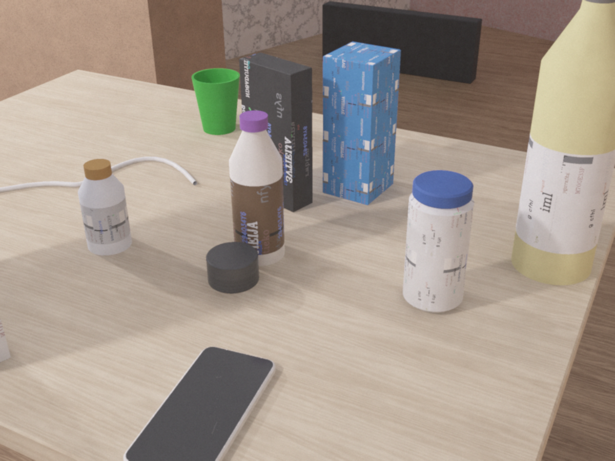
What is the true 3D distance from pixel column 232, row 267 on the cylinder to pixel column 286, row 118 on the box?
Roughly 0.214 m.
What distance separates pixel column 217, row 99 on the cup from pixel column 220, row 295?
It comes to 0.437 m.
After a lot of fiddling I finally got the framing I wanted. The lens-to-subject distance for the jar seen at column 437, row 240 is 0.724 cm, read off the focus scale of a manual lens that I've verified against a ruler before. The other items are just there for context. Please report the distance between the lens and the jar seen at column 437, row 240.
About 0.724 m, going by the photo. Is 0.724 cm a typo?
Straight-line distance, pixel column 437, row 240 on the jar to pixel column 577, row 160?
About 0.163 m.
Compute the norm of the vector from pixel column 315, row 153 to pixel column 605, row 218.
About 0.417 m.
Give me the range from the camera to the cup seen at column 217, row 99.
About 1.146 m.
